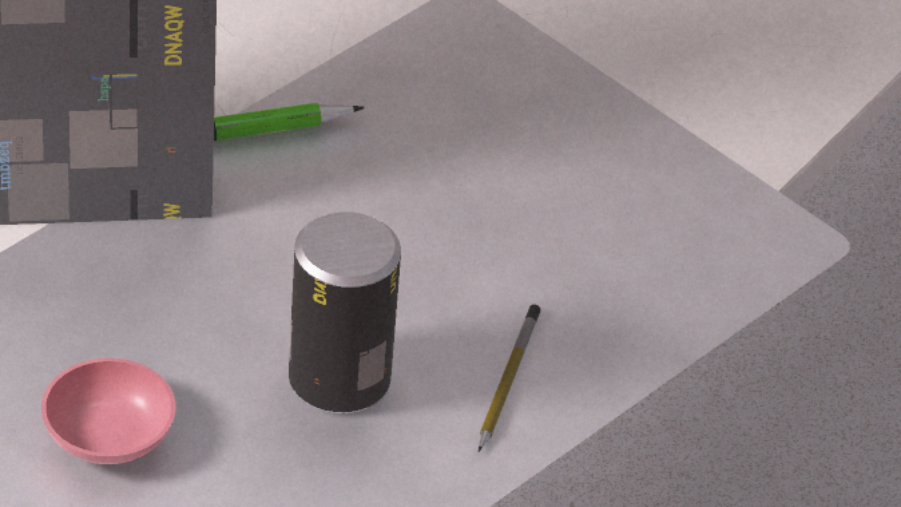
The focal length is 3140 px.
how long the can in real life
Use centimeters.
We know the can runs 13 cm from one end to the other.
13 centimeters
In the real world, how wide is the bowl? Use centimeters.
8 centimeters
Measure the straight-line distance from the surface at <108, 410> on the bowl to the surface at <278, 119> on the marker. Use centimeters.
29 centimeters
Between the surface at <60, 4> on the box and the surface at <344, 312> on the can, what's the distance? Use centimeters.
27 centimeters
